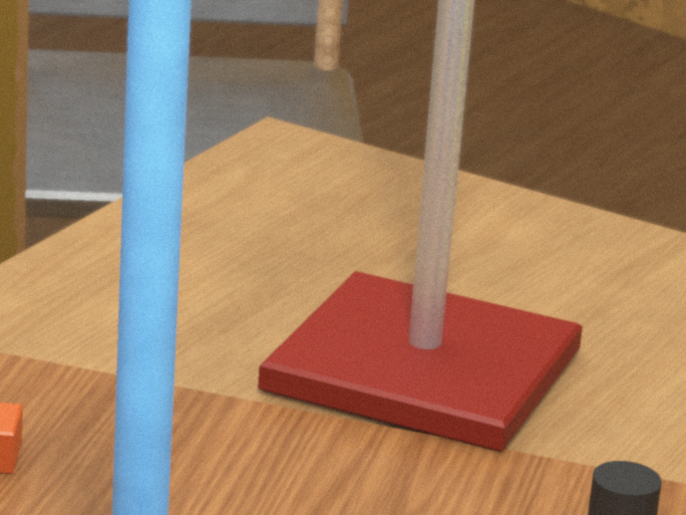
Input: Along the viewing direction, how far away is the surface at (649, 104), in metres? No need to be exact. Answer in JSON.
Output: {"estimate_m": 4.1}
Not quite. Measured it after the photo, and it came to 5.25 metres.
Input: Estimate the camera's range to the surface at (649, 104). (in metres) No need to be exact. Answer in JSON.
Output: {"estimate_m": 5.25}
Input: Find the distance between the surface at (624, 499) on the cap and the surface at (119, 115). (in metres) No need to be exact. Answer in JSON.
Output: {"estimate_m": 2.22}
